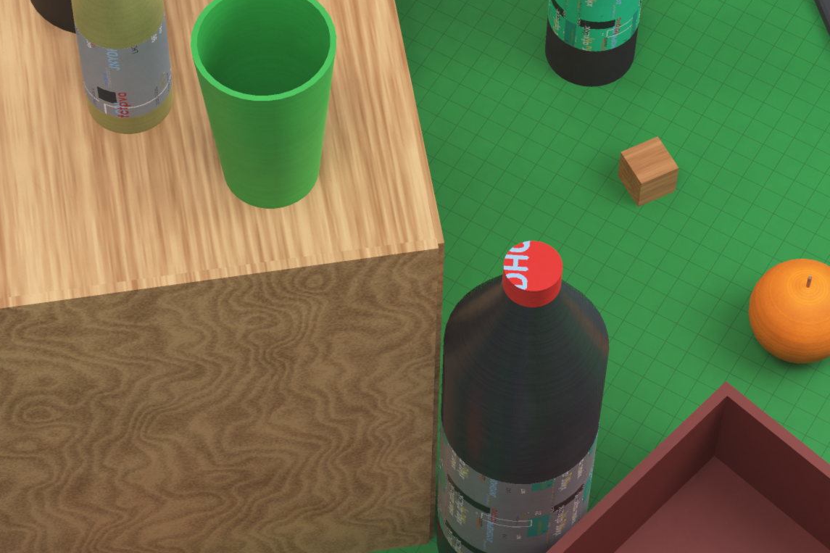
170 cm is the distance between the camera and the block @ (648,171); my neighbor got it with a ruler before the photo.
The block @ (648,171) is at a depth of 170 cm.
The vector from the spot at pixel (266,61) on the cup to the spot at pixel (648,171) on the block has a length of 44 cm.
